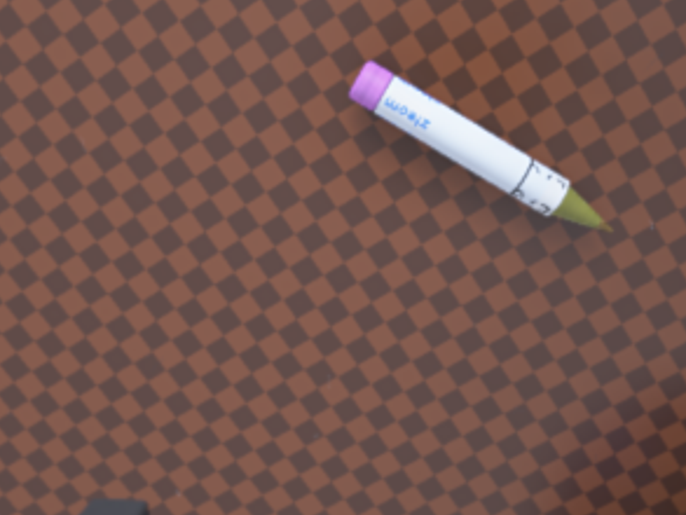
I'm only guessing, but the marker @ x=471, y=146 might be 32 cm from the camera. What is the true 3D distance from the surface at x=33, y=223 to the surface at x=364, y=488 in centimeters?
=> 15.2
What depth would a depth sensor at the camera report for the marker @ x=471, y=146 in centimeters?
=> 25.6
